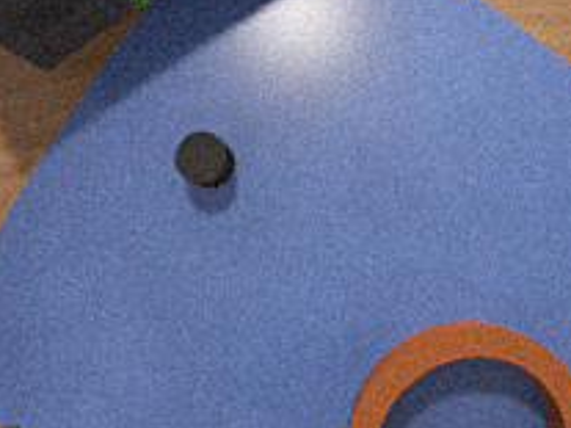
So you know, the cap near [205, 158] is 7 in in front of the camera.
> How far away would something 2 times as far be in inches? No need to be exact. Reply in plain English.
It works out to 14 in.
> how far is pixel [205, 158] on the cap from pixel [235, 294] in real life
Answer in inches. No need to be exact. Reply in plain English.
The segment joining pixel [205, 158] on the cap and pixel [235, 294] has a length of 2 in.
